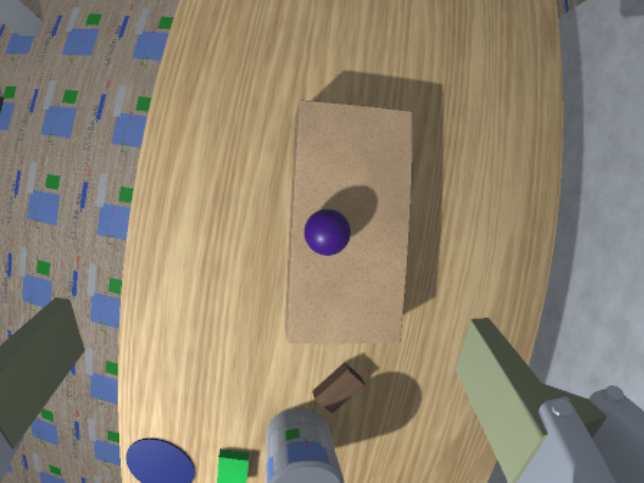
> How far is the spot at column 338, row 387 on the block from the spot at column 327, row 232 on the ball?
190 millimetres.
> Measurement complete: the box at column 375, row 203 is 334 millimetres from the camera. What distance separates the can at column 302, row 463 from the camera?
296 millimetres.
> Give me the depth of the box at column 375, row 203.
334 millimetres.
